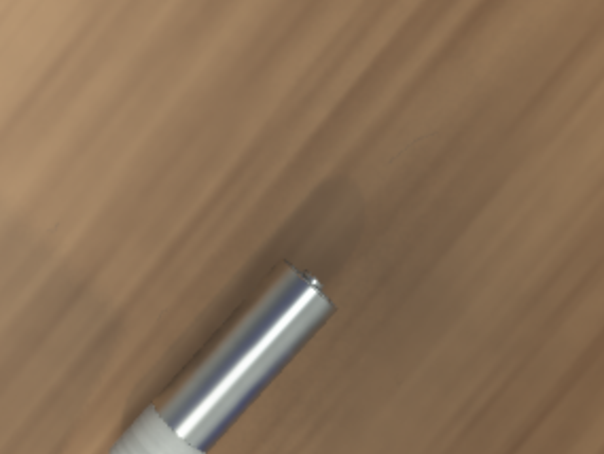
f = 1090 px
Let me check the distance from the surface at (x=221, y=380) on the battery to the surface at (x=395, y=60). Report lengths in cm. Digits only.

6.8

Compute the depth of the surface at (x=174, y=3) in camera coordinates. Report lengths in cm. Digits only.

19.7

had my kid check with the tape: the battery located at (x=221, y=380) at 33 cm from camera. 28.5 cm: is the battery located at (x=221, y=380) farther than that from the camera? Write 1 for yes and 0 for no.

1

